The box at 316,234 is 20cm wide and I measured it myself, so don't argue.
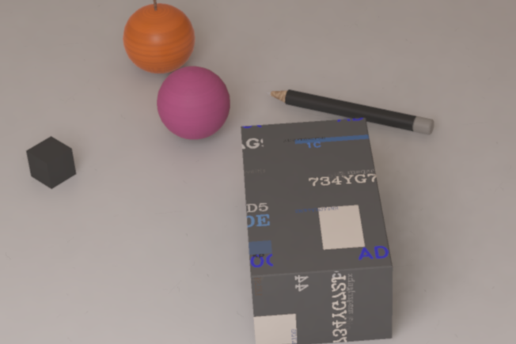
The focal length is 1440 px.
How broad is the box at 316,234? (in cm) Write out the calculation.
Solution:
Physical size ≈ 20.0 cm (as stated)
There's nothing to calculate: the width is 20.0 cm.
